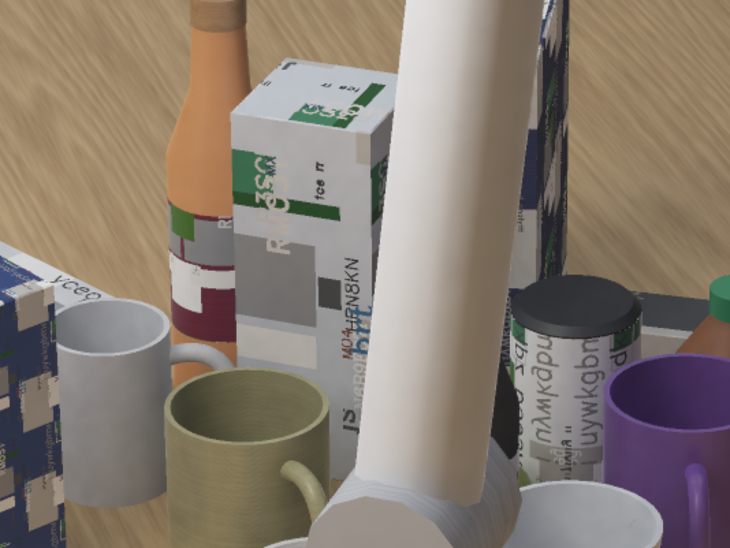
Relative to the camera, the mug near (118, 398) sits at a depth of 7.6 feet.
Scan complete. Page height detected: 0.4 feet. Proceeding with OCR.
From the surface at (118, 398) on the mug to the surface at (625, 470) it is 0.9 feet.
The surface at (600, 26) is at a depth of 9.5 feet.
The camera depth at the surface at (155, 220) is 8.7 feet.
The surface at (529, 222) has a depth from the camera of 7.8 feet.
